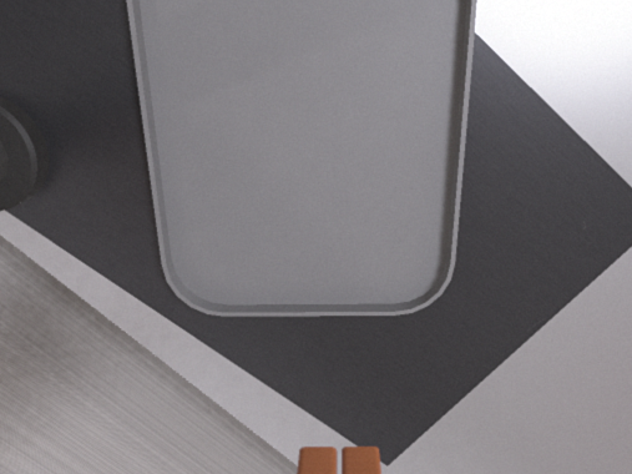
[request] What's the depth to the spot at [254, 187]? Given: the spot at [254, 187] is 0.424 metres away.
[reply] 0.424 metres
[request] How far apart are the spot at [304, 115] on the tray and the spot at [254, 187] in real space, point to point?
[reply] 0.074 metres
